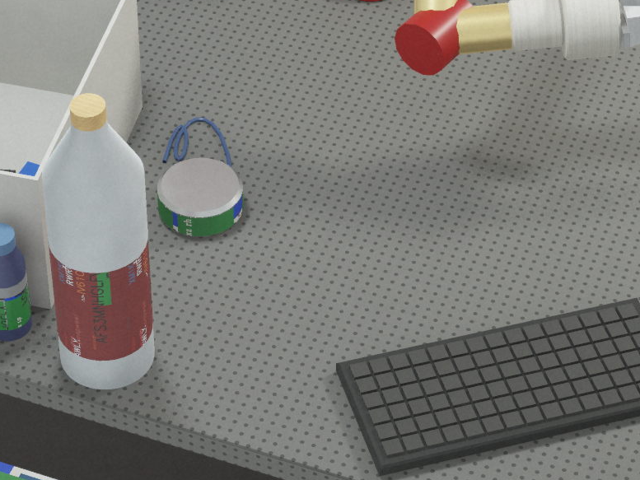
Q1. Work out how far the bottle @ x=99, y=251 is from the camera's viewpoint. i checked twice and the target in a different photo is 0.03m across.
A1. 1.84m

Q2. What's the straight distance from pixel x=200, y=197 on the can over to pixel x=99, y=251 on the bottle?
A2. 0.27m

